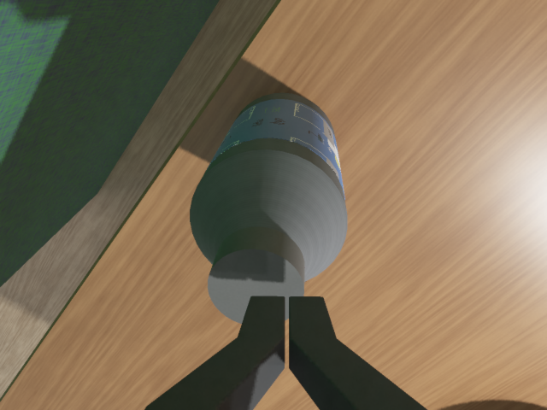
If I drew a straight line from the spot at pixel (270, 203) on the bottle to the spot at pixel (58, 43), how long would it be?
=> About 306 mm apart.
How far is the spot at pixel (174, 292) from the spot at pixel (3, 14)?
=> roughly 208 mm
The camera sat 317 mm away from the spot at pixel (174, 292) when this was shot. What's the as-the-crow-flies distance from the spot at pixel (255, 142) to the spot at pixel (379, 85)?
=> Straight line: 105 mm.
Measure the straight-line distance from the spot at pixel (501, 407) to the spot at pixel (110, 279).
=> I get 327 mm.
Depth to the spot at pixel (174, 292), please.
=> That's 317 mm.
